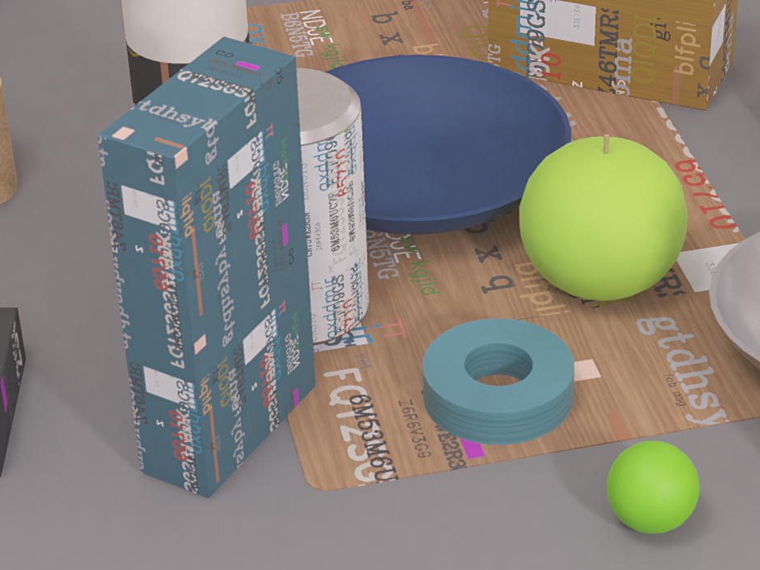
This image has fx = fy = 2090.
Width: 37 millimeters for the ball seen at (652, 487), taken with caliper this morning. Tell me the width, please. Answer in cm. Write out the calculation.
True size = 3.7 cm (as stated)
There's nothing to calculate: the width is 3.7 cm.
